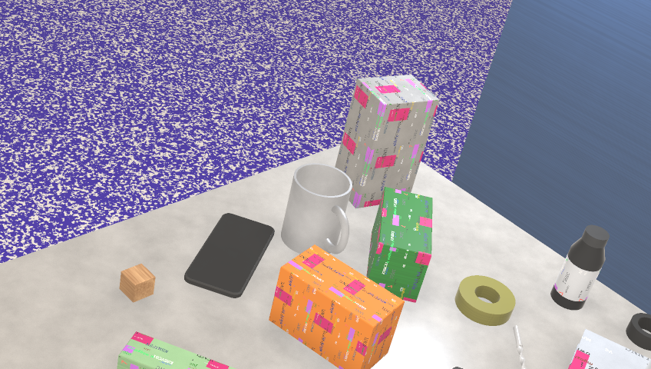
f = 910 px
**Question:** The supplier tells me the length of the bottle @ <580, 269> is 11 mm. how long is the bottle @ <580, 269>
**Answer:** 11 mm can't be right. It looks like about 11.4 centimeters.

